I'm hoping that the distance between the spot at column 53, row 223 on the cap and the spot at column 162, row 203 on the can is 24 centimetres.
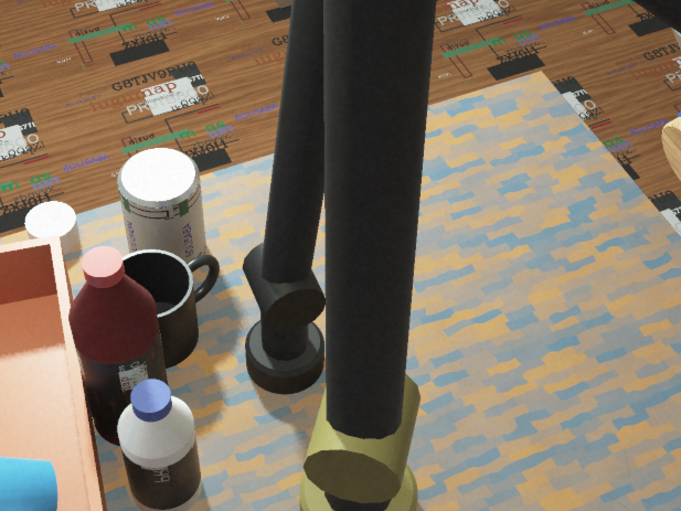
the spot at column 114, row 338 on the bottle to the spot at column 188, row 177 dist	21.9 centimetres.
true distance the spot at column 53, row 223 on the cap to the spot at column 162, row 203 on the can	14.8 centimetres.
